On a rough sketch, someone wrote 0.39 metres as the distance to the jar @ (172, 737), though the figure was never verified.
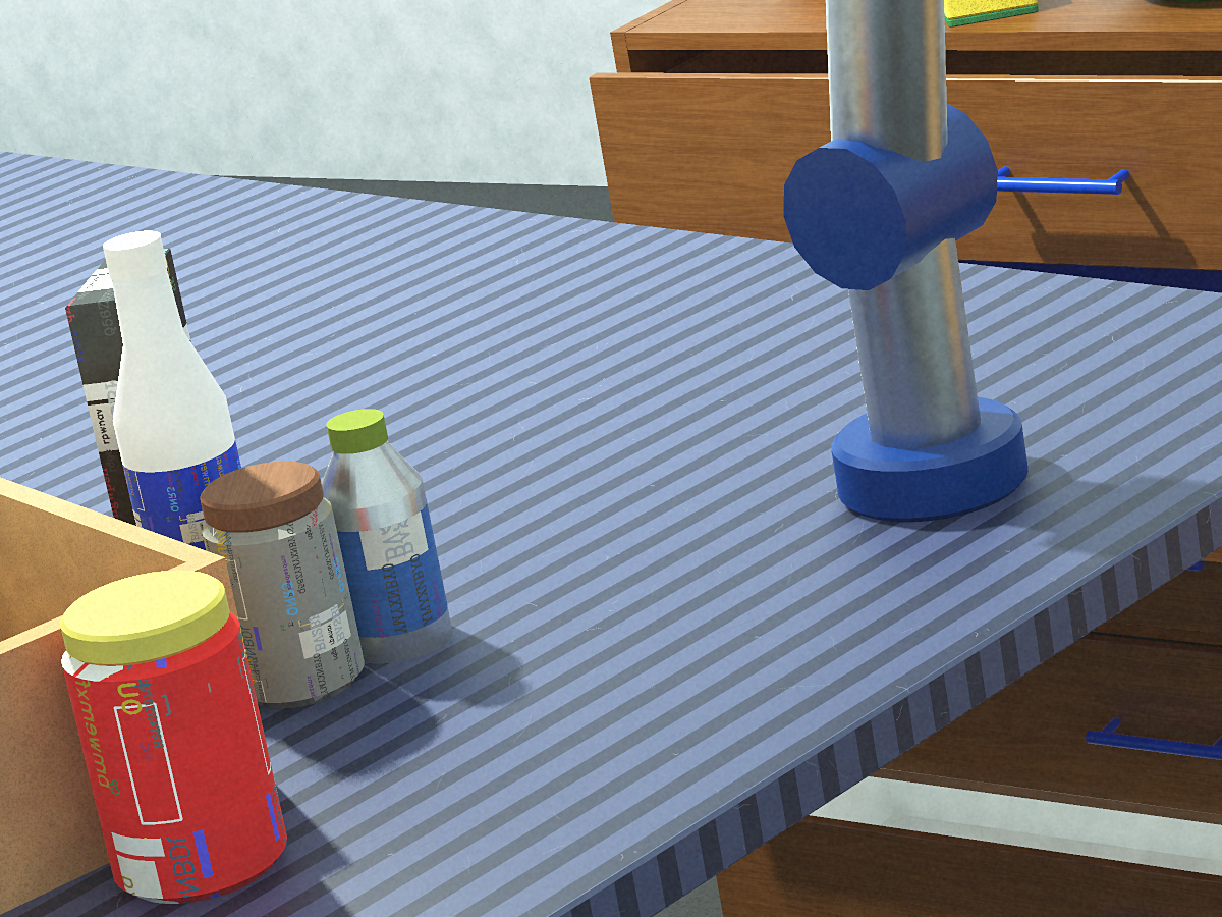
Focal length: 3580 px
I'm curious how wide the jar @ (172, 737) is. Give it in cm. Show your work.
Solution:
Distance ~ 162.4 cm
Opposite edges: (84, 758), (259, 716)
Size in pixels = sqrt((259 - 84)**2 + (758 - 716)**2) = 180 px
True size = distance * size in pixels / focal length = 162.4 * 180 / 3580 = 8.2 cm
